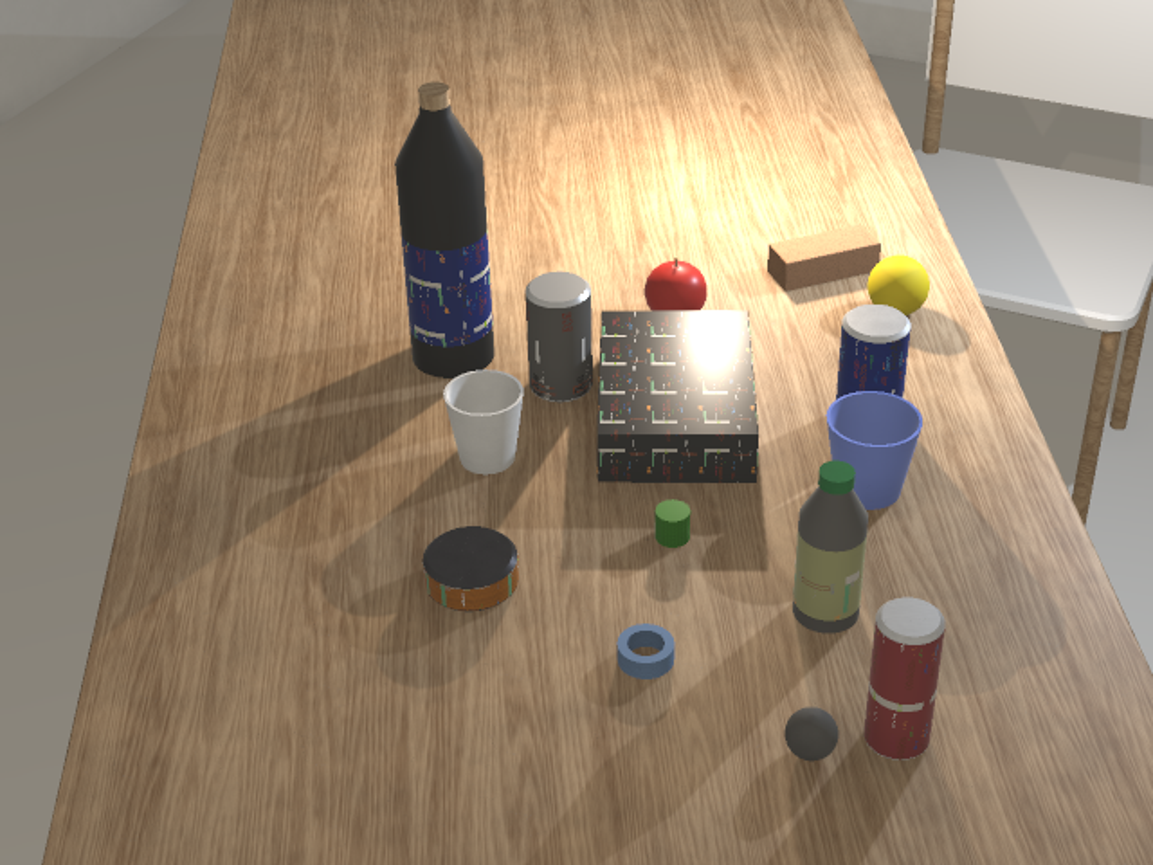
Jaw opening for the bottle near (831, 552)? 0.06 meters
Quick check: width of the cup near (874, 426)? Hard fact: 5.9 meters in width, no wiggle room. Roughly 0.07 meters. The 5.9 meters figure must have the wrong number or unit.
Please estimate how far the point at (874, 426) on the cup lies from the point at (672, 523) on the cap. 0.23 meters
